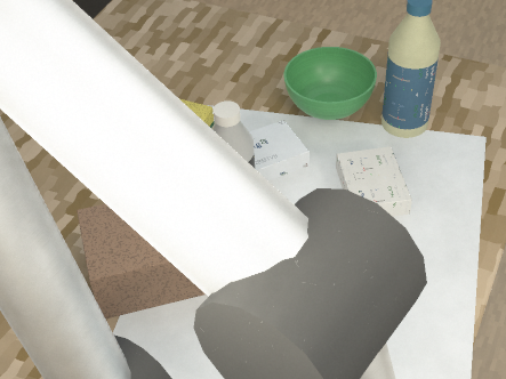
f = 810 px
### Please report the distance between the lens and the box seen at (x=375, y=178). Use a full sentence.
Relative to the camera, the box seen at (x=375, y=178) sits at a depth of 101.3 cm.

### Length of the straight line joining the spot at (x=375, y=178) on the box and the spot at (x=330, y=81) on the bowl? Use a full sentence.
The Euclidean distance from the spot at (x=375, y=178) on the box to the spot at (x=330, y=81) on the bowl measures 22.3 cm.

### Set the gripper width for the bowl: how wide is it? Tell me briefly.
For the bowl, the width is 12.4 cm.

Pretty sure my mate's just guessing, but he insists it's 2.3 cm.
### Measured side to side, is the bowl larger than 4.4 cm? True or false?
True.

